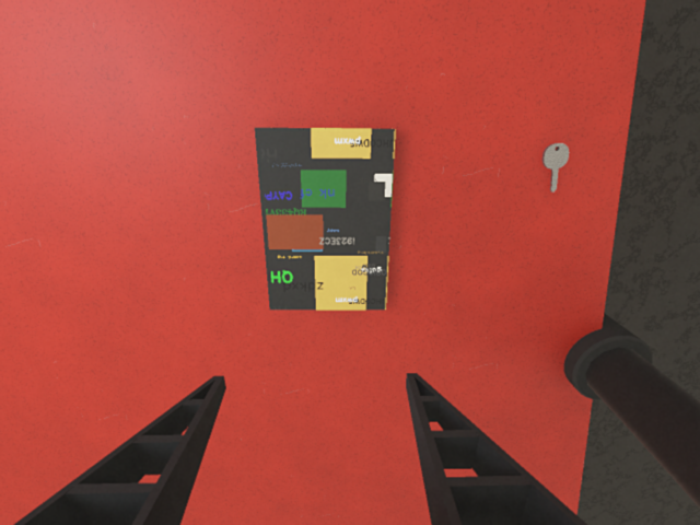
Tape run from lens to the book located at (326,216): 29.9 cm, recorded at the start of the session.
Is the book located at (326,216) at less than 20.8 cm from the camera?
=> No
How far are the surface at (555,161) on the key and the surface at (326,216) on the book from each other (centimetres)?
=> 19.9
